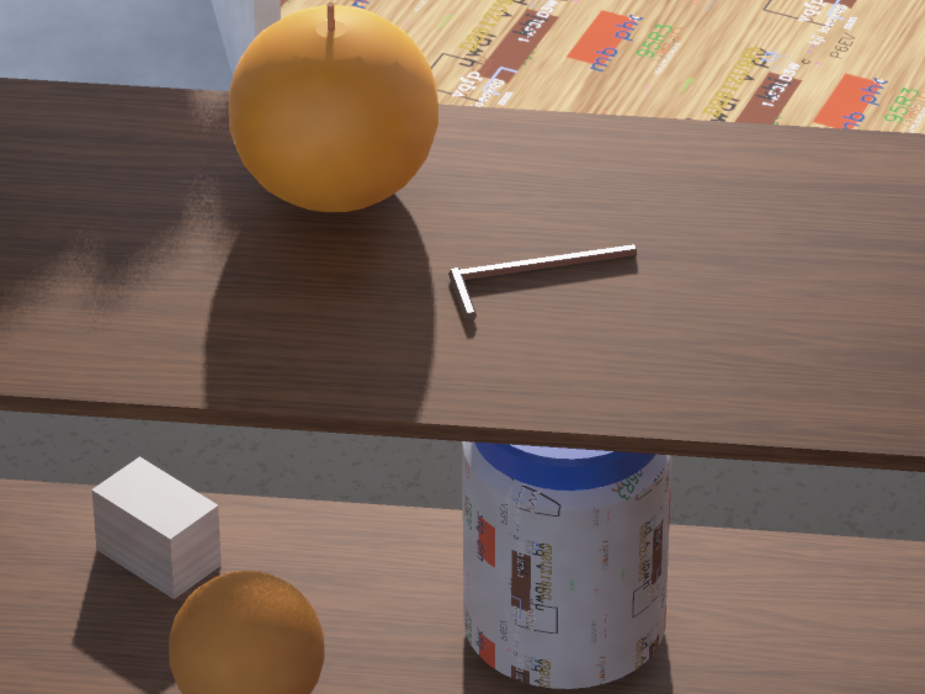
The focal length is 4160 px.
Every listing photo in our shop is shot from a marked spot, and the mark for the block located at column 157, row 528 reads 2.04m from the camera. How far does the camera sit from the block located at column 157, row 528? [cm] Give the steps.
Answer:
Depth ~ 204.0 cm (your figure)
There's nothing to calculate: the depth is 204.0 cm.
